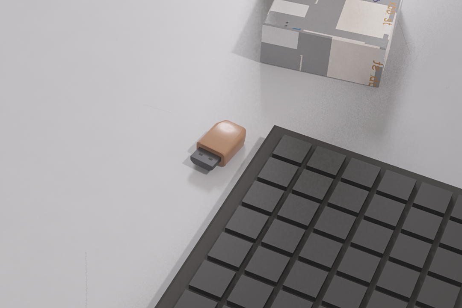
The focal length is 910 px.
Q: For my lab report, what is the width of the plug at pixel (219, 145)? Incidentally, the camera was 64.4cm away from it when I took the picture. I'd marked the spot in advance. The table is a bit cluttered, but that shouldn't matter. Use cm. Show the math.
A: Distance from the camera ≈ 64.4 cm (your figure)
Edge pixels: (206, 133), (231, 158)
Apparent size = sqrt((231 - 206)^2 + (158 - 133)^2) = 35 px
Physical size = distance from the camera * apparent size / focal length = 64.4 * 35 / 910 = 2.5 cm
